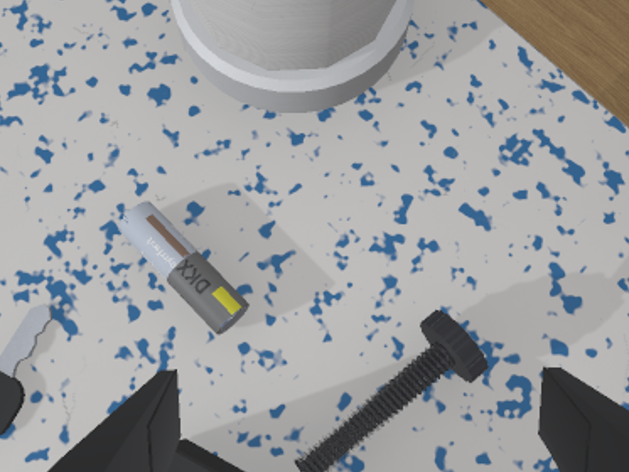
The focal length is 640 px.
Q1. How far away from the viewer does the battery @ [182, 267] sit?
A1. 20.7 centimeters

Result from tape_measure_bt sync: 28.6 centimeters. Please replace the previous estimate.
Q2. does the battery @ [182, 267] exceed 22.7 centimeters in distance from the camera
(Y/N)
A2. Y

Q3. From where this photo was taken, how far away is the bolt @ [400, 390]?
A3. 27.2 centimeters

